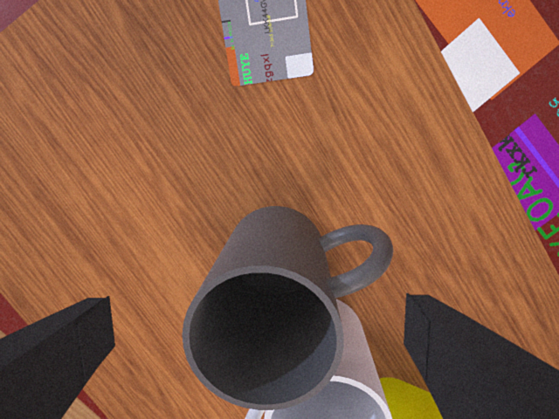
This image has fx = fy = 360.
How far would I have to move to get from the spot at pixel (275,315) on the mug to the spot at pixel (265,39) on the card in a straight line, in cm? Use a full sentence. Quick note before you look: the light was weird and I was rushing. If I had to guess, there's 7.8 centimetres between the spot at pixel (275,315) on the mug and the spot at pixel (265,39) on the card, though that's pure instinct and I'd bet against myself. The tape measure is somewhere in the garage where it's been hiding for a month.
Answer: The segment joining the spot at pixel (275,315) on the mug and the spot at pixel (265,39) on the card has a length of 17.8 centimetres.
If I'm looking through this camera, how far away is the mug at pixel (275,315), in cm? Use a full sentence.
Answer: Along the camera's viewing axis, the mug at pixel (275,315) is 23.8 centimetres out.
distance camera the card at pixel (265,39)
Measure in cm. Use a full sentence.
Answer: In camera coordinates, the card at pixel (265,39) has a depth of 23.1 centimetres.
